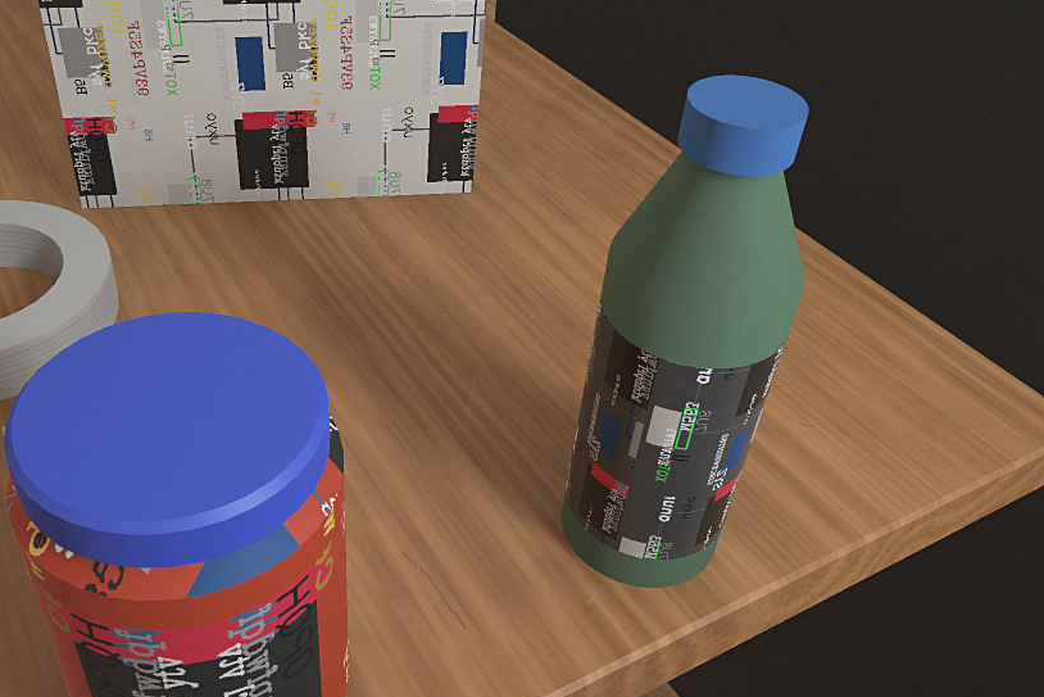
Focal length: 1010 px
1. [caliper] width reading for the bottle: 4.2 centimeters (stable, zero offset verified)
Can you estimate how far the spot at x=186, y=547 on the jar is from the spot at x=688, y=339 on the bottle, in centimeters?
~11.5 cm
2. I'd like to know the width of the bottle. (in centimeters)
4.2 cm
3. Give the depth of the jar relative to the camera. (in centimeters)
~17.2 cm
